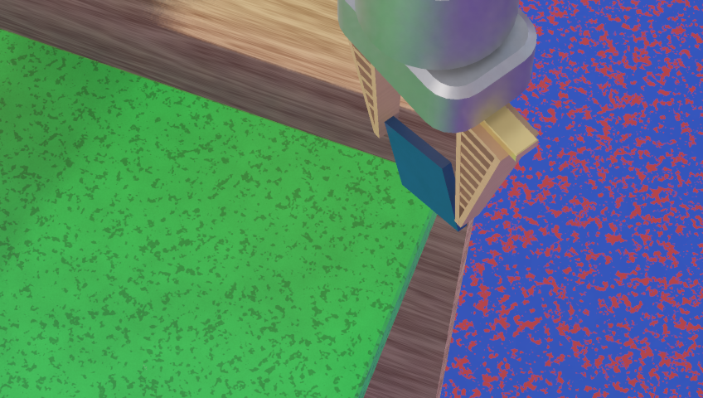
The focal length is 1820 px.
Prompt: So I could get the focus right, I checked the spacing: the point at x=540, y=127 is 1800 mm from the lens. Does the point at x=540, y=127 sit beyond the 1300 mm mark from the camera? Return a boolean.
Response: True

